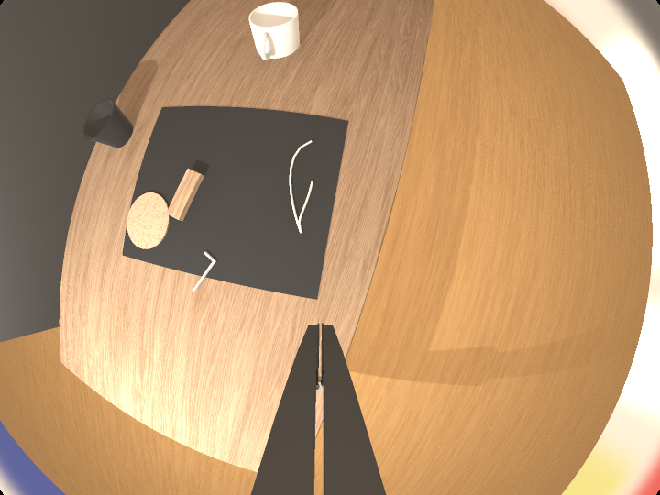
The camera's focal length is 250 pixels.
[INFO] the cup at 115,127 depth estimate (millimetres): 318
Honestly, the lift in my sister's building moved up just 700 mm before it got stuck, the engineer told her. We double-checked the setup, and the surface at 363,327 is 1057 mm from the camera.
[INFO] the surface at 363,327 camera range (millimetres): 1057
